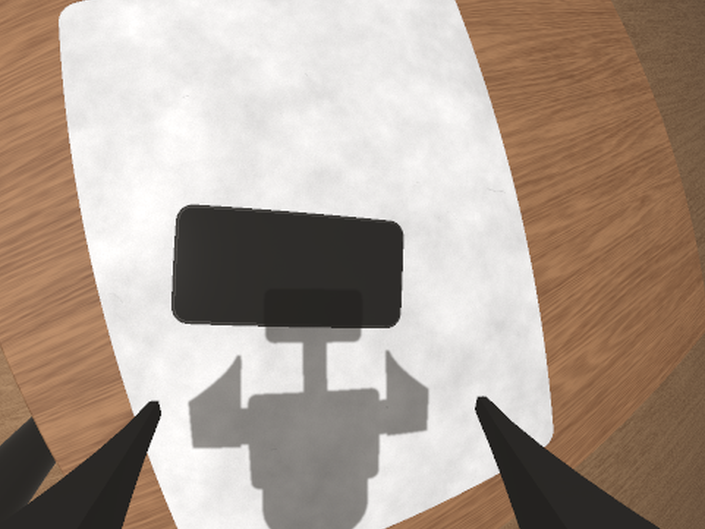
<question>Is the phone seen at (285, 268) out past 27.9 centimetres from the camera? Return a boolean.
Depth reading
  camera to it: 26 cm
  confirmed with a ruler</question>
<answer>False</answer>
